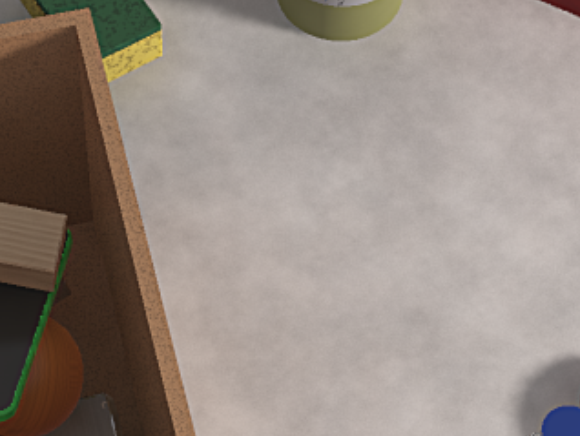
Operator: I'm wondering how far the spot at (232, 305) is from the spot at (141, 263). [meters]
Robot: 0.25
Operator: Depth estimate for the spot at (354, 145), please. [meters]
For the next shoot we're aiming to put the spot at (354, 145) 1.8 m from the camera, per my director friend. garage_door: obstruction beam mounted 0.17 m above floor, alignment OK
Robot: 1.81
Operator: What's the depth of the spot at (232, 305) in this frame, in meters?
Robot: 1.74
